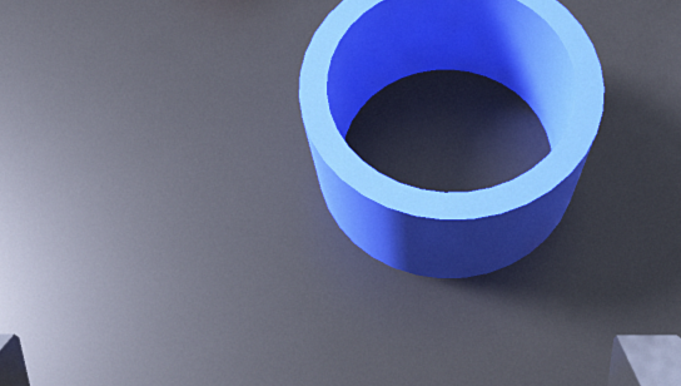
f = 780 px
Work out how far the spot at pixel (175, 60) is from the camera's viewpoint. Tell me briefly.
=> 12.2 in, roughly.
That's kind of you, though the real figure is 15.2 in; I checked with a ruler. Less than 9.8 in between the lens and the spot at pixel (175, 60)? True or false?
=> False
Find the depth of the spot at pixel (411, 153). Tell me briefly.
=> 13.8 in.
